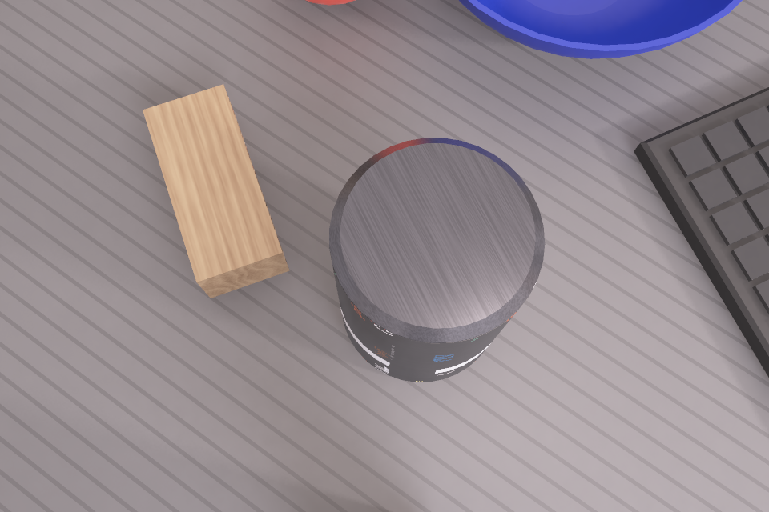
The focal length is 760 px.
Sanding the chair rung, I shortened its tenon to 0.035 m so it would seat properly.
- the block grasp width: 0.04 m
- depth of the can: 0.26 m
